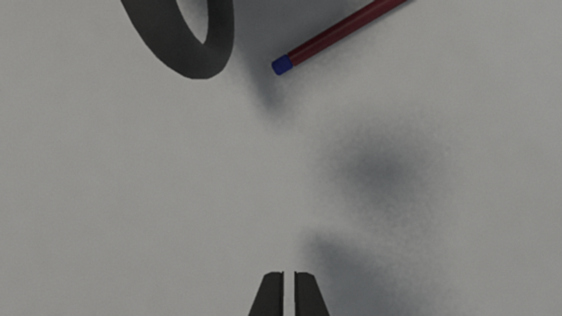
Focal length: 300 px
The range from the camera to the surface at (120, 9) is 0.14 metres.
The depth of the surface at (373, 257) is 0.18 metres.
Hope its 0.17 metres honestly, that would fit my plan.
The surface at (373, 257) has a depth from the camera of 0.18 metres.
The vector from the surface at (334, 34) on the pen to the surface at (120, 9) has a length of 0.1 metres.
